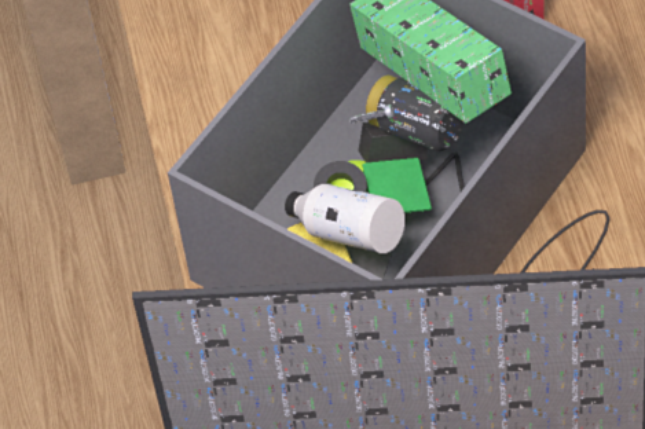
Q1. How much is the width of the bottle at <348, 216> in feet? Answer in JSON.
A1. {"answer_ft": 0.2}

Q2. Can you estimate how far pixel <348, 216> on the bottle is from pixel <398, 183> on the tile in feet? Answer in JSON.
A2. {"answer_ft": 0.5}

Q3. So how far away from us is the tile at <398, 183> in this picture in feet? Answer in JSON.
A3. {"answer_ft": 10.5}

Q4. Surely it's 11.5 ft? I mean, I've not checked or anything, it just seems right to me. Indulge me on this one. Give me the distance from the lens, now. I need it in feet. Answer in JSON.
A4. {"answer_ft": 10.5}

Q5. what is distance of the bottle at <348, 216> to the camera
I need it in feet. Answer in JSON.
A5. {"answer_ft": 10.1}

